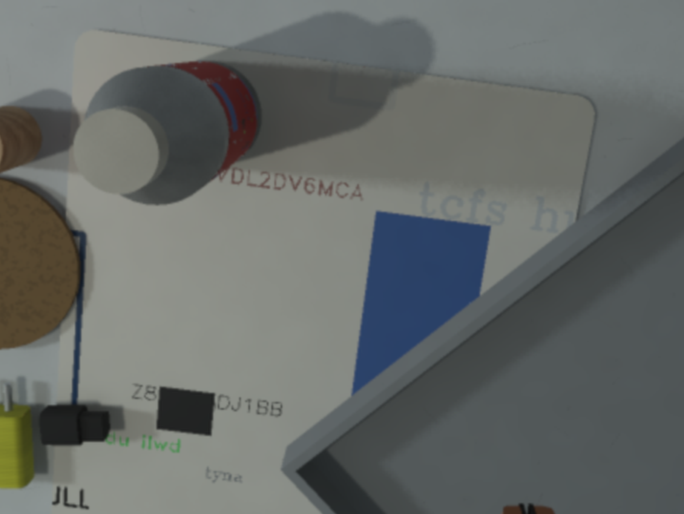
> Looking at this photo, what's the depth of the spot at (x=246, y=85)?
40.5 centimeters
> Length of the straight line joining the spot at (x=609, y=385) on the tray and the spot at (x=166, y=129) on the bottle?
28.5 centimeters
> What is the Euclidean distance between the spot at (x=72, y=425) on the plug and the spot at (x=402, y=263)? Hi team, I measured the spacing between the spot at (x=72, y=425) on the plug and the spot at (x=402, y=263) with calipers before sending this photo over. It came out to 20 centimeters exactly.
20 centimeters
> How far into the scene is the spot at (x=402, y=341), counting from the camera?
44.6 centimeters
